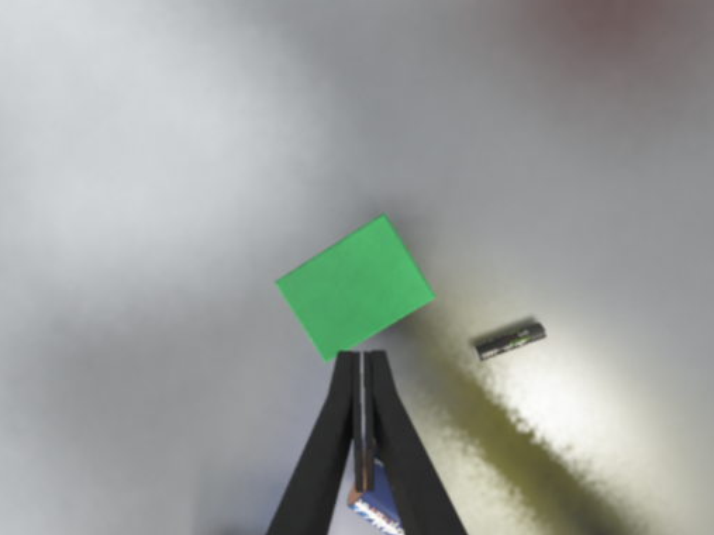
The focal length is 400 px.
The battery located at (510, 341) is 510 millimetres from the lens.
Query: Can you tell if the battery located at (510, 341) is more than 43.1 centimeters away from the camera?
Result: yes
